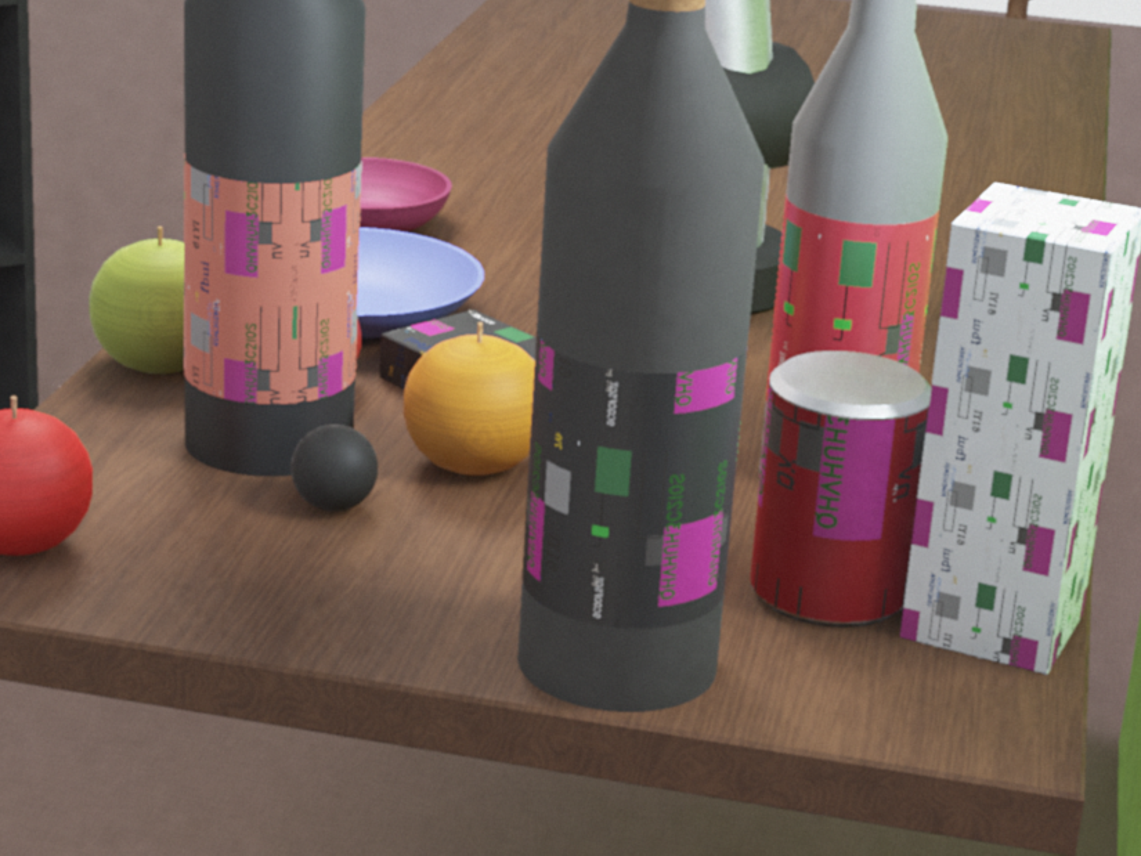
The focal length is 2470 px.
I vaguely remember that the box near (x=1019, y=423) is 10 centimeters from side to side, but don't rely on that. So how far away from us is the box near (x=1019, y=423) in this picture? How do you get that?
True span ≈ 8.4 cm
Edges: (929, 414), (1108, 442)
Span in the image = √((1108 − 929)² + (442 − 414)²) = 181 px
Depth = focal length × true span / span in the image = 2470 × 8.4 / 181 = 114.6 cm
